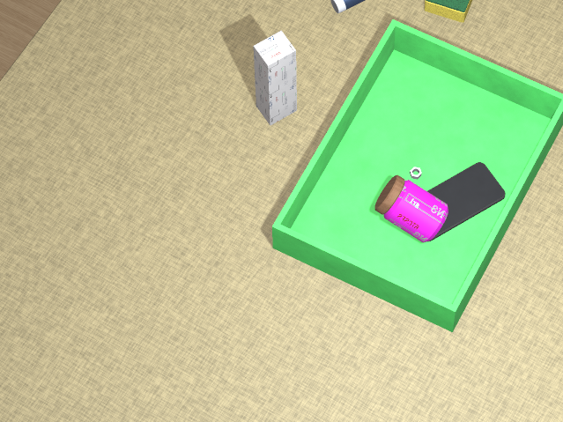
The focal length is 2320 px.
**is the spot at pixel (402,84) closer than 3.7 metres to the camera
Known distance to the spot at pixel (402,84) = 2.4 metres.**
Yes

